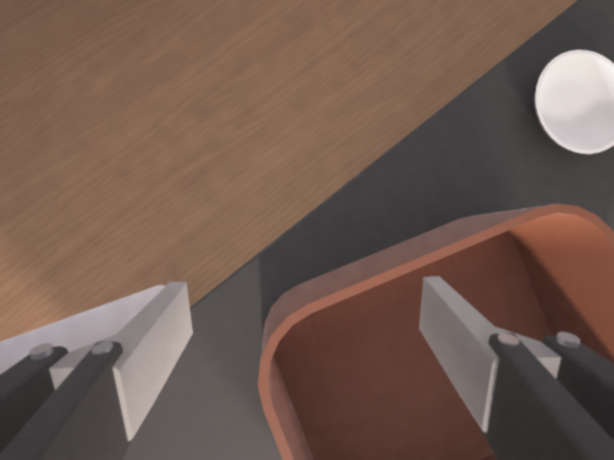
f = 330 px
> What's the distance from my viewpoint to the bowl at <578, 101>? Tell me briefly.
The depth is 30.4 centimetres.
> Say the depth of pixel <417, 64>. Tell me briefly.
116.3 centimetres, roughly.
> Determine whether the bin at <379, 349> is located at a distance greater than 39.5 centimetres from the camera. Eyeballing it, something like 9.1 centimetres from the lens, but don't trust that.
no
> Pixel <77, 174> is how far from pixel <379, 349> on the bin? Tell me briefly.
Looks like 112.2 centimetres.
